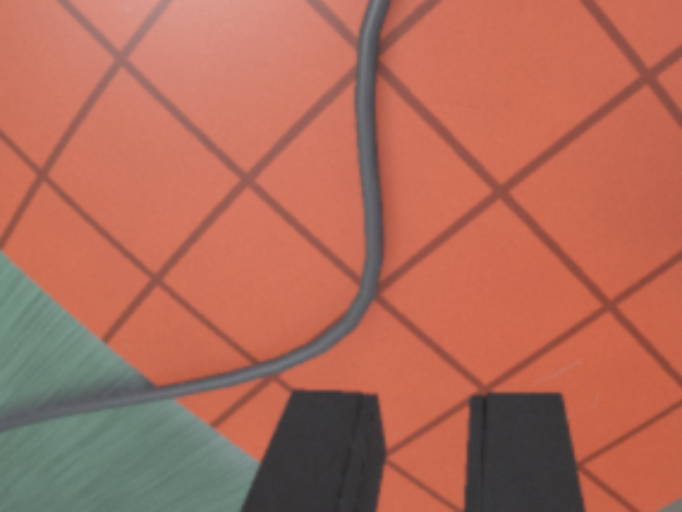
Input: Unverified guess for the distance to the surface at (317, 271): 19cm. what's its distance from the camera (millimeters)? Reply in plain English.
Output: Along the camera's viewing axis, the surface at (317, 271) is 205 millimetres out.
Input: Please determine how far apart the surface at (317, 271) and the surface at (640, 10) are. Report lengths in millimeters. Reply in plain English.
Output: The 3D distance between the surface at (317, 271) and the surface at (640, 10) comes to 116 millimetres.
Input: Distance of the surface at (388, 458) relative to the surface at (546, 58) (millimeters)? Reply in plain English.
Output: The straight-line distance between the surface at (546, 58) and the surface at (388, 458) is 150 millimetres.
